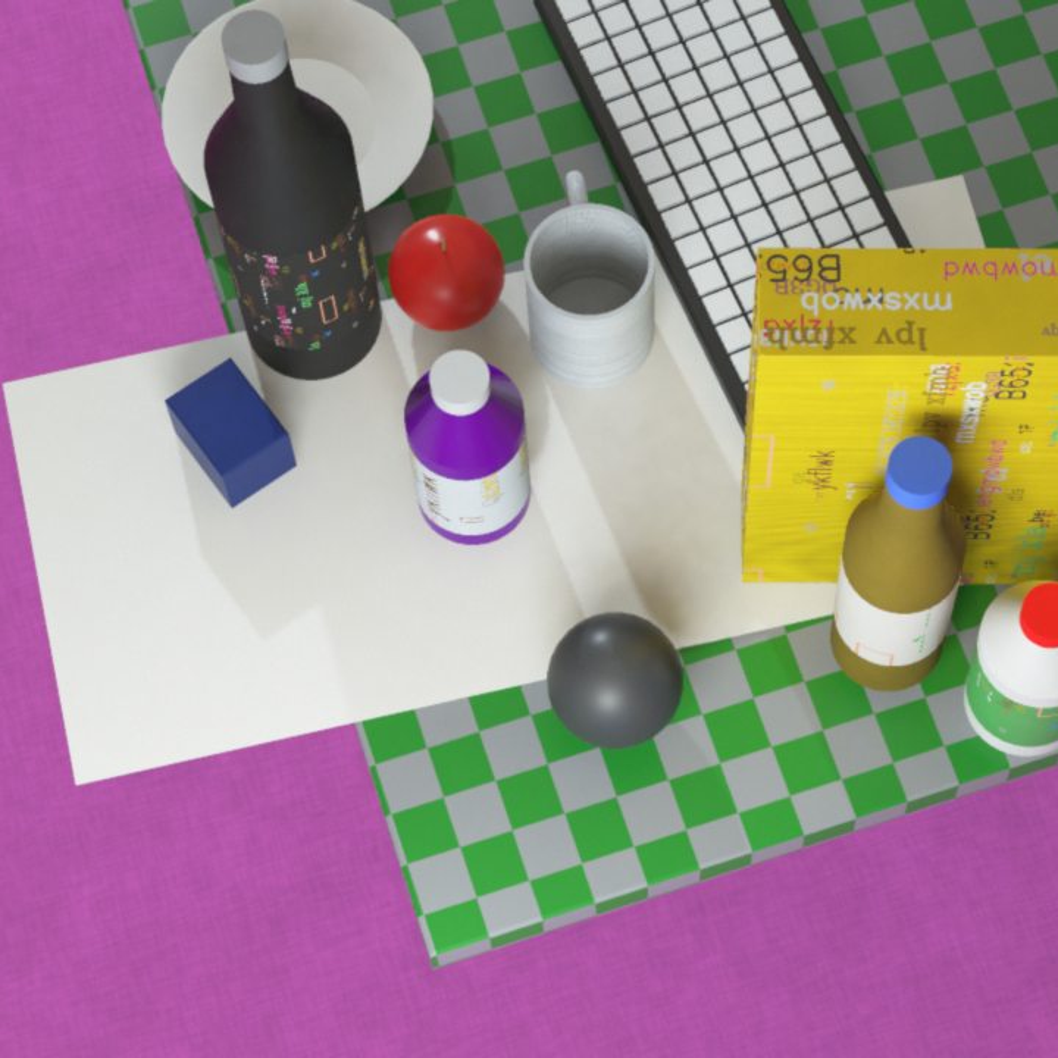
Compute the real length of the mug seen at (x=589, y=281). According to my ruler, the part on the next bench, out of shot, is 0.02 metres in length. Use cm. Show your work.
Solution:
Distance ≈ 176.5 cm
Opposite edges: (589, 204), (589, 388)
Size in pixels = 388 - 204 = 184 px
Focal length ≈ 3270 px
True size = distance * size in pixels / focal length = 176.5 * 184 / 3270 = 9.9 cm
